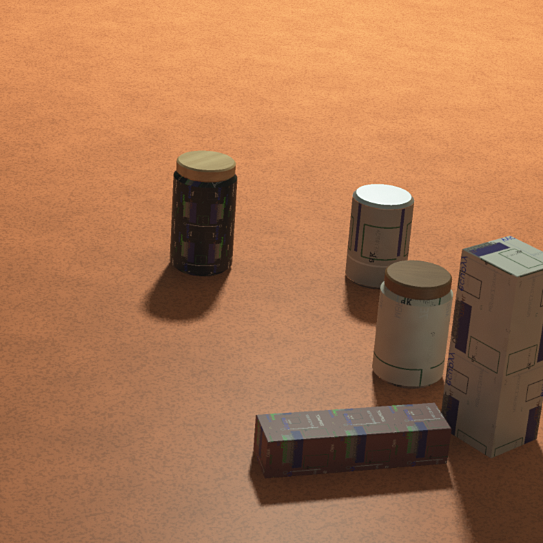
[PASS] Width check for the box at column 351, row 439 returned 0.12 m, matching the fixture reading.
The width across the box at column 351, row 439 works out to 0.12 m.
